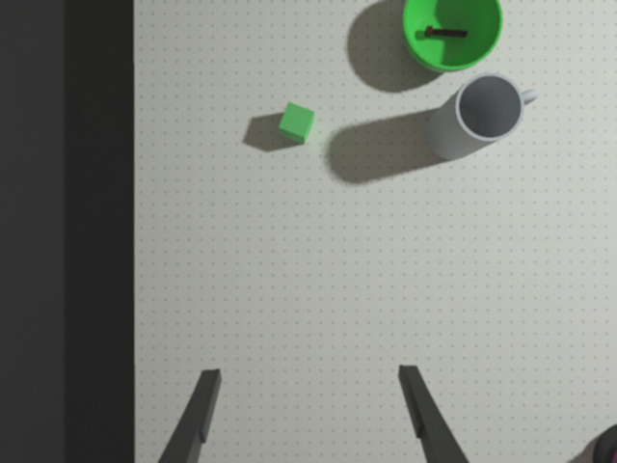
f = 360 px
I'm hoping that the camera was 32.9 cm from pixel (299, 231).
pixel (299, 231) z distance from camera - 43.5 cm
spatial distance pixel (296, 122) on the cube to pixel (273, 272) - 17.5 cm
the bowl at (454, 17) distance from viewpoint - 43.2 cm
